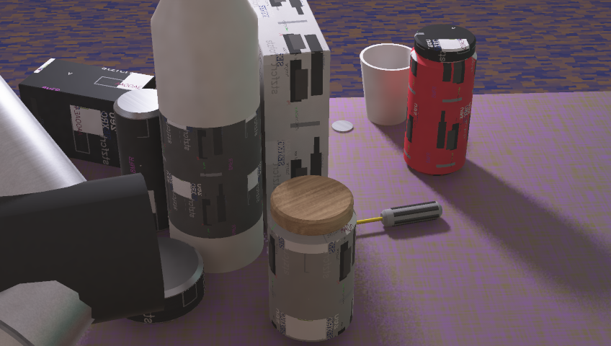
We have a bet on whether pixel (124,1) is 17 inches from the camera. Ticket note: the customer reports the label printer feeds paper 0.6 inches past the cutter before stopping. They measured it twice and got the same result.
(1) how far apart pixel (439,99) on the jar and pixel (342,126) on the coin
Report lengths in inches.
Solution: 6.6 inches
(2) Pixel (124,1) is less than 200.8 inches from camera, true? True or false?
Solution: true
